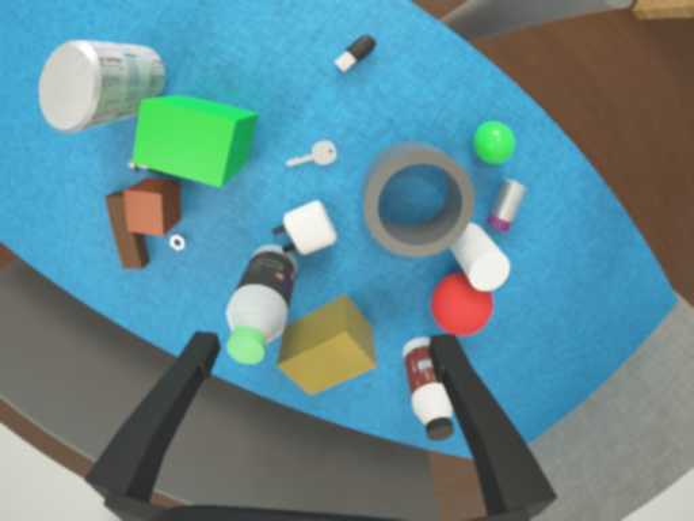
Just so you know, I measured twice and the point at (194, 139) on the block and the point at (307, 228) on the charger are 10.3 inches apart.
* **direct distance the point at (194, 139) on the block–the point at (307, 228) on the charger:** 10.3 inches
